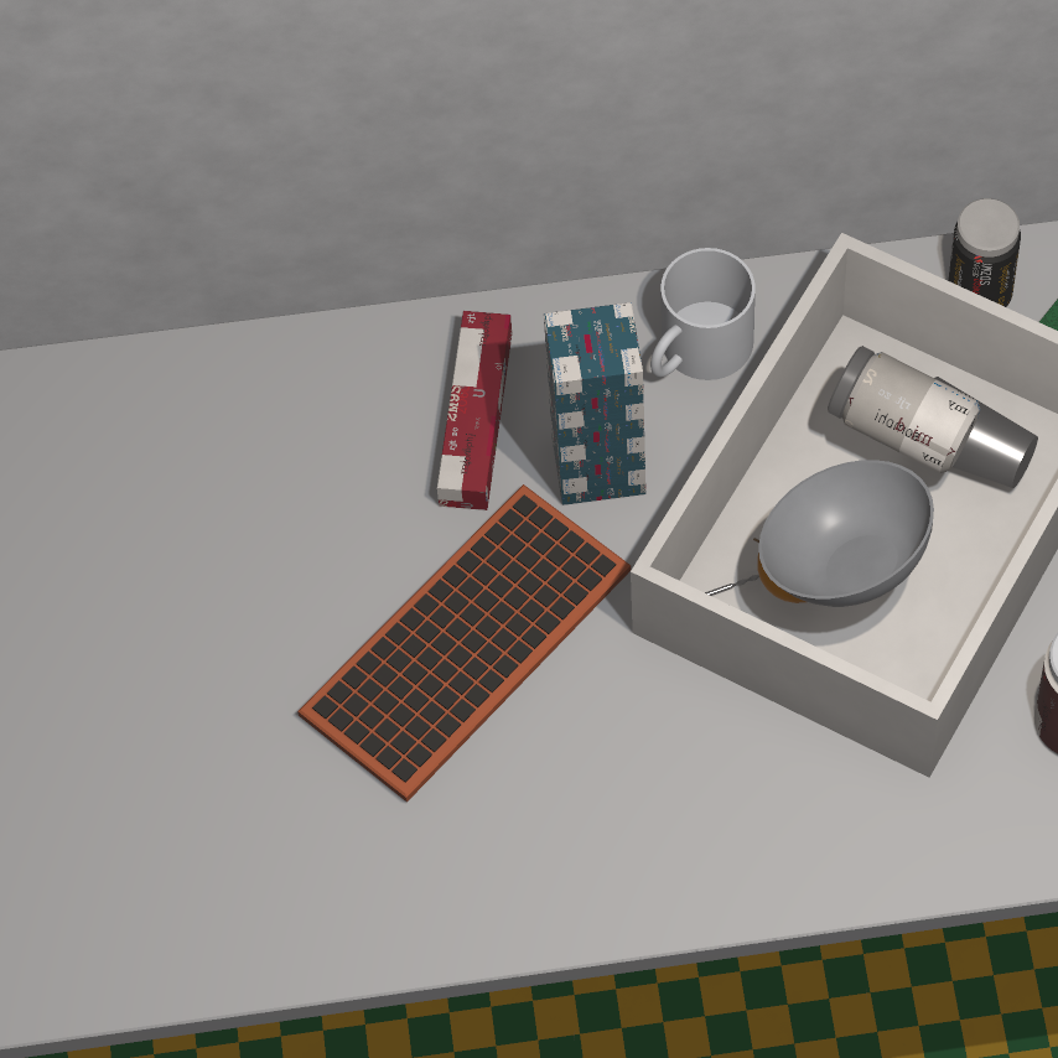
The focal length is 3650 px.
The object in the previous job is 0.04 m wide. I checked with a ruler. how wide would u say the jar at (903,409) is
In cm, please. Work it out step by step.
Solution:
Depth ~ 326.3 cm
Endpoints: (885, 445), (921, 373)
Size in pixels = sqrt((921 - 885)**2 + (445 - 373)**2) = 80 px
True size = depth * size in pixels / focal length = 326.3 * 80 / 3650 = 7.2 cm
